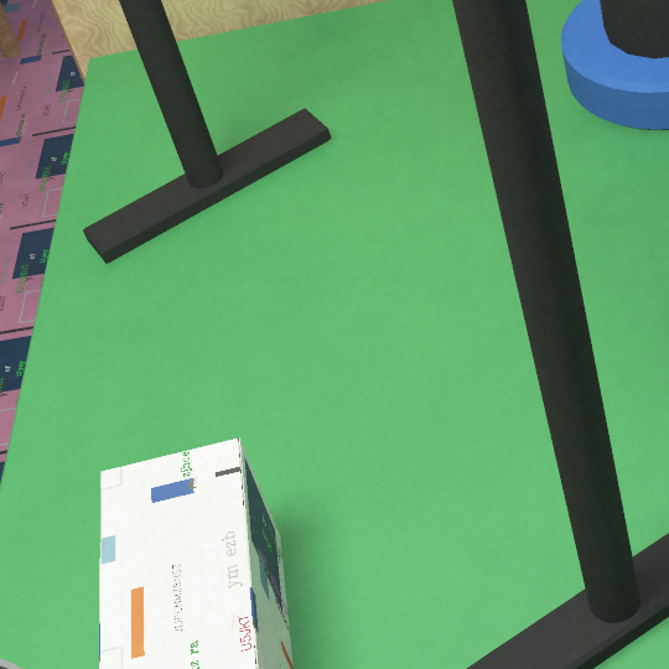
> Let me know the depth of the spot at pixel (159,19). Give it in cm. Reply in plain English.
Its depth is about 92 cm.
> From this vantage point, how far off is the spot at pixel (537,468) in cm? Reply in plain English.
80 cm, roughly.
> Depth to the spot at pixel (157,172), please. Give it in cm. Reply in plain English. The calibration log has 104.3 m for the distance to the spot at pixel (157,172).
104.3 m can't be right. It looks like about 104.3 cm.
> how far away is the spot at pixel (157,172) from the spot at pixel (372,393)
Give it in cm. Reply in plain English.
approx 26 cm
